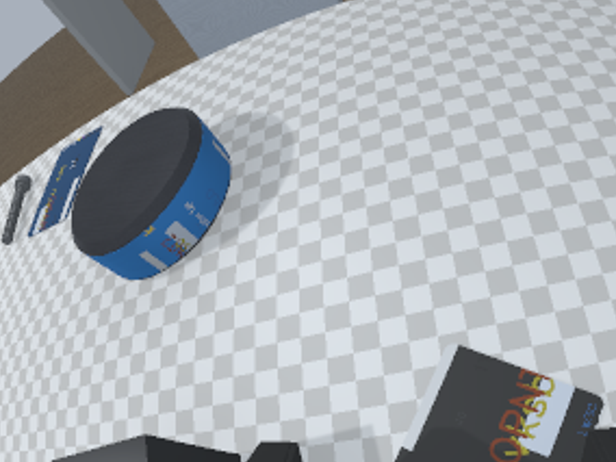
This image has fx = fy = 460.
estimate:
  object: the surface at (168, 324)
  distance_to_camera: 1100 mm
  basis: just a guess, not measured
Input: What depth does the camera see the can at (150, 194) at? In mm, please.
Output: 192 mm
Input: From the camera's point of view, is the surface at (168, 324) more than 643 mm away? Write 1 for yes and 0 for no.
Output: 0
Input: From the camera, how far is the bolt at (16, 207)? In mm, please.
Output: 332 mm
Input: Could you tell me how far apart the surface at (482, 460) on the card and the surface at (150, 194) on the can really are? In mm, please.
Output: 164 mm
